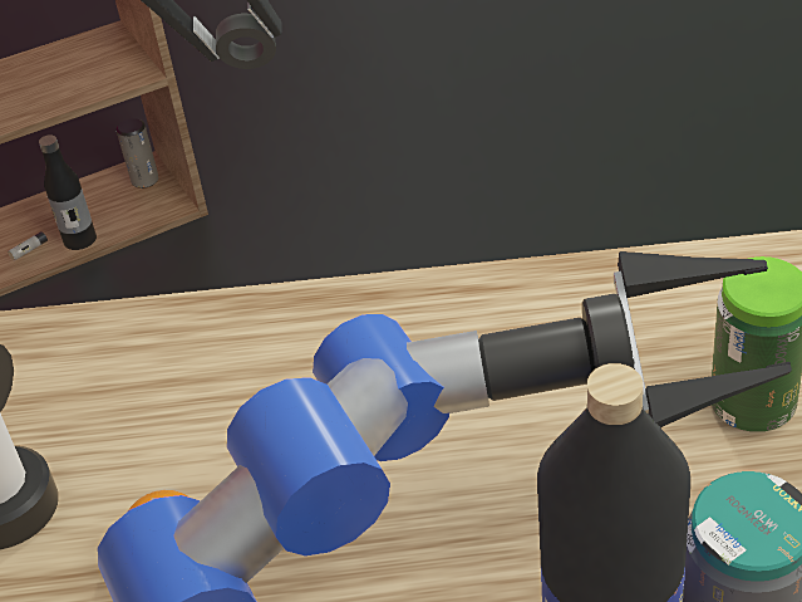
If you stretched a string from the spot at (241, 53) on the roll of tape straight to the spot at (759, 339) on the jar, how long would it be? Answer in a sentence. Going straight from the spot at (241, 53) on the roll of tape to the spot at (759, 339) on the jar covers 59.1 cm.
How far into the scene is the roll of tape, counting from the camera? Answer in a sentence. Along the camera's viewing axis, the roll of tape is 133.3 cm out.
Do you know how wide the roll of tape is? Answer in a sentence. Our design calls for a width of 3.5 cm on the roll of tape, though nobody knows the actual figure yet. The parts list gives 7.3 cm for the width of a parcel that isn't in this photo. Width-wise, the roll of tape comes in at 5.4 cm.
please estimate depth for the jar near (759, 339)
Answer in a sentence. The jar near (759, 339) is at a depth of 105.5 cm.
